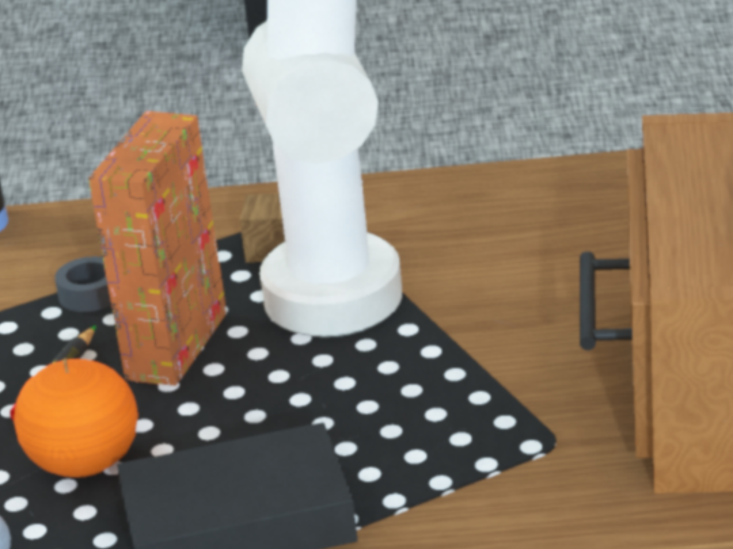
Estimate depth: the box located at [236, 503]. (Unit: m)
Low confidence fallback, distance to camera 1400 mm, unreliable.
1.42 m
